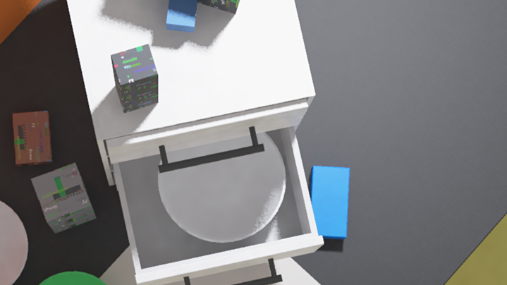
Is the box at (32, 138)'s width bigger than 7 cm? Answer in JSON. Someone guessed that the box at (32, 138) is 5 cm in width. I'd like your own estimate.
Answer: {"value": false}
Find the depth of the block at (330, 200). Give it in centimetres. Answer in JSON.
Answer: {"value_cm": 245}
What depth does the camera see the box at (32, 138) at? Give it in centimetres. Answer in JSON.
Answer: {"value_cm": 246}
